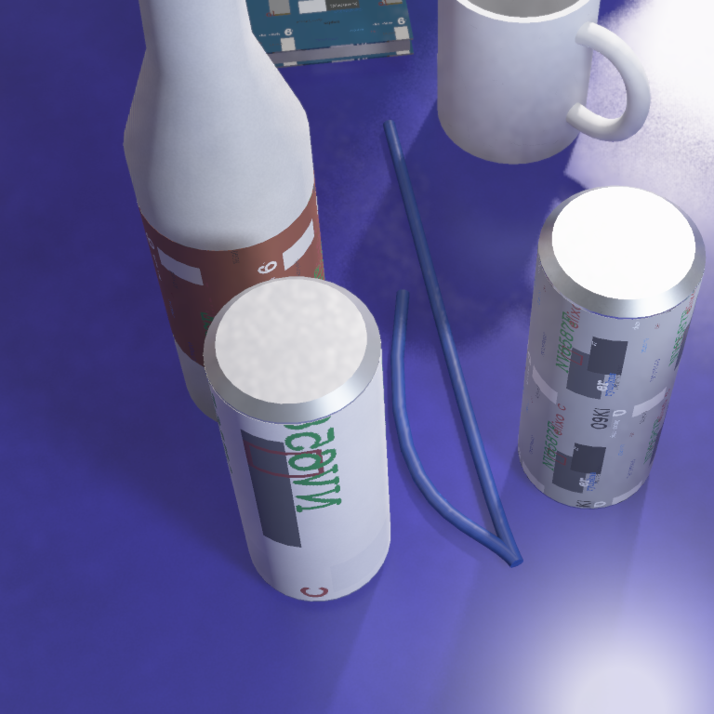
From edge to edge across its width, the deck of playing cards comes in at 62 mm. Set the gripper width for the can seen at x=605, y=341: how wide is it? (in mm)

51 mm.

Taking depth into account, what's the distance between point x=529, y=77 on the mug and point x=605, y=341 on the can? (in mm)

188 mm.

